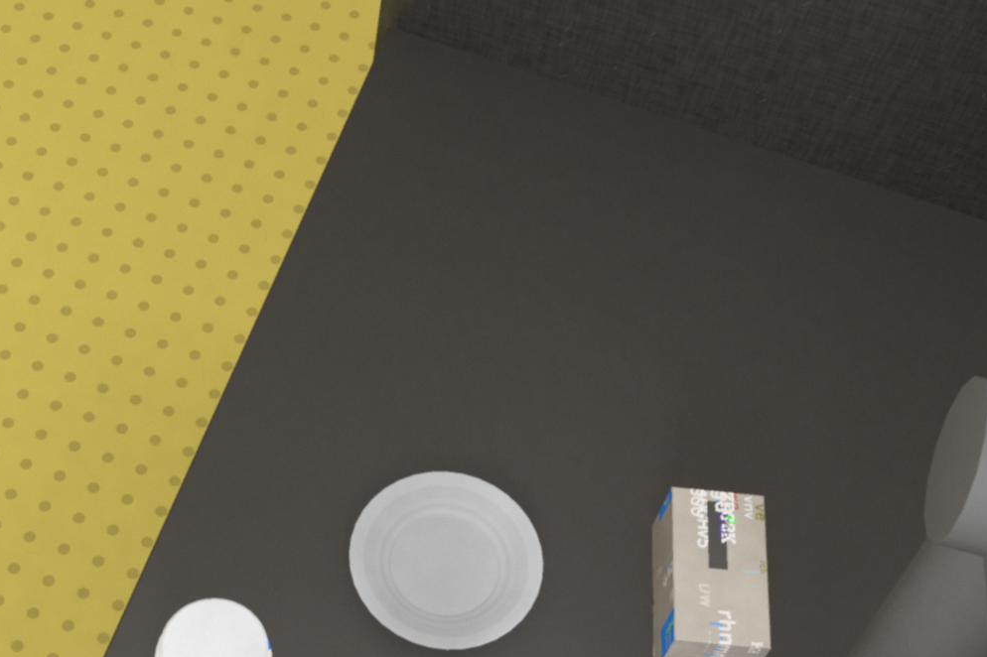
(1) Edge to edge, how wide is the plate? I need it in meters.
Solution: 0.15
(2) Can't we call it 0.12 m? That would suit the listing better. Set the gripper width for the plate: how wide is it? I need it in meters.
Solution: 0.15
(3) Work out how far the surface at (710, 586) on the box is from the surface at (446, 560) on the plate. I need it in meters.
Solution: 0.2
